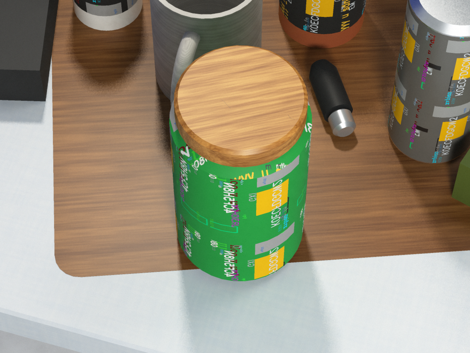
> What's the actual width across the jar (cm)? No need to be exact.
Roughly 7 centimeters.
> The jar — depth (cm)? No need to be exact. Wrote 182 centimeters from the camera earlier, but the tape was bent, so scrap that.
Roughly 72 centimeters.
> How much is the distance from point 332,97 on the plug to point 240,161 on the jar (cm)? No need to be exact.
Roughly 17 centimeters.
